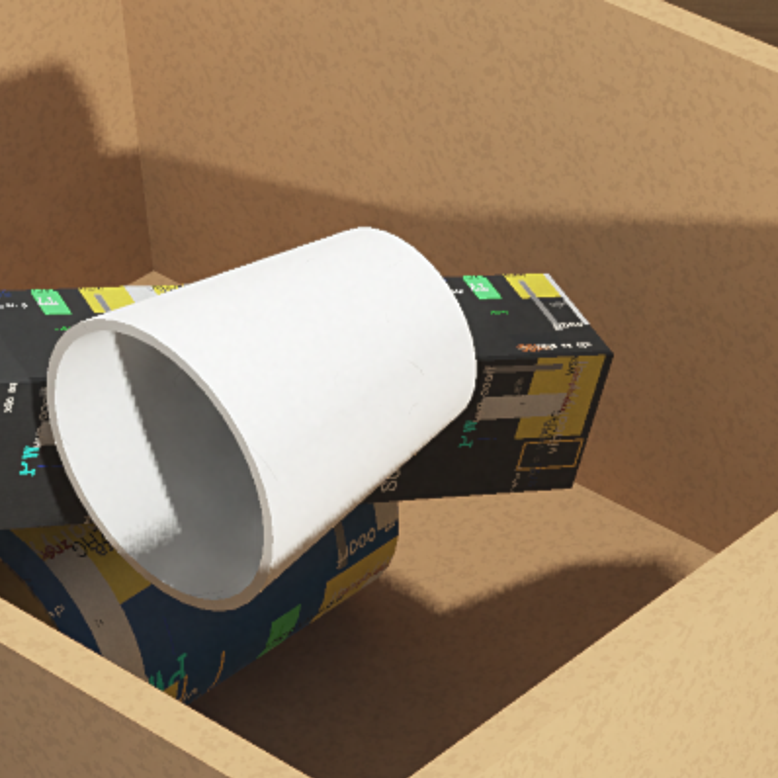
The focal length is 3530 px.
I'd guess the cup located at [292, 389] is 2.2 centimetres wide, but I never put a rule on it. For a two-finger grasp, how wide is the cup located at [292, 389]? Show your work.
Depth ≈ 83.3 cm
Opposite edges: (170, 291), (359, 503)
Span in the image = √((359 − 170)² + (503 − 291)²) = 284 px
Physical span = depth × span in the image ÷ focal length = 83.3 × 284 ÷ 3530 = 6.7 cm
